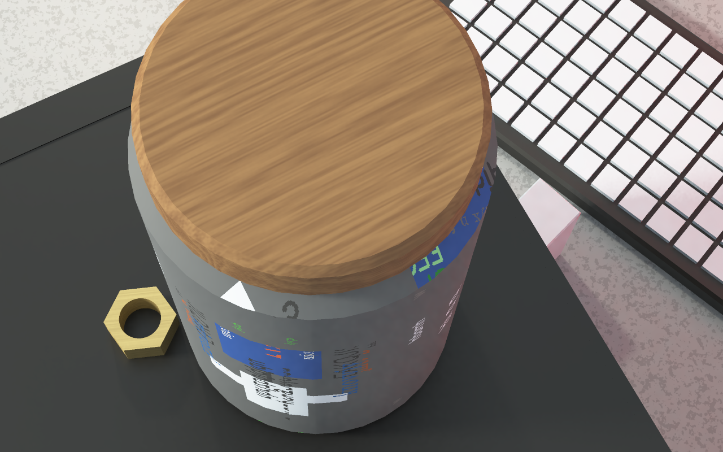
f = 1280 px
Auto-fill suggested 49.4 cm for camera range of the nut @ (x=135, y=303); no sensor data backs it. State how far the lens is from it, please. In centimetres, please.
39.6

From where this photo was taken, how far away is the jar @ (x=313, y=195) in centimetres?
26.1

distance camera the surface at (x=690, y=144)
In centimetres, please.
73.5

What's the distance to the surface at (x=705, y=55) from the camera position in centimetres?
75.4

